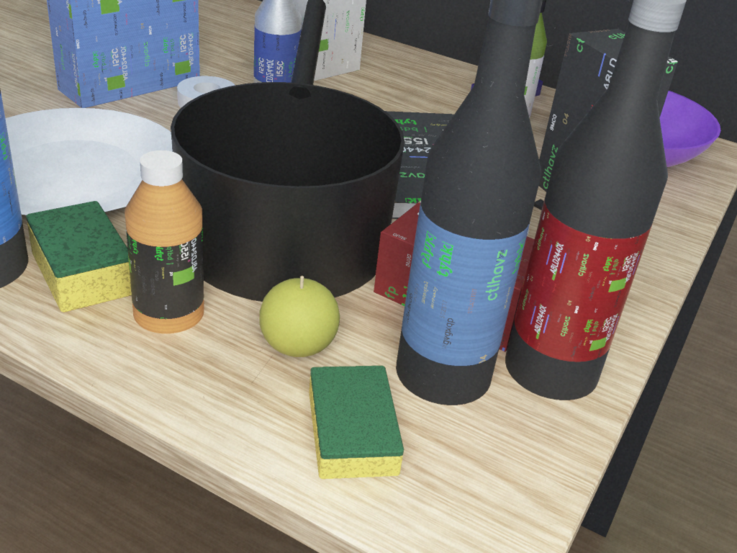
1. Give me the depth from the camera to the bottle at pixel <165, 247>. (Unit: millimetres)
633 mm.
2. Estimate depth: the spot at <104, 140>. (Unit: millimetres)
918 mm.
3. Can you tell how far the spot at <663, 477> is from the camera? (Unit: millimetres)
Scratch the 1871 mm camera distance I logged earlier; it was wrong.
1727 mm.
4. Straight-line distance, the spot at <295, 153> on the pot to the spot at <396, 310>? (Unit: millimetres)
219 mm.
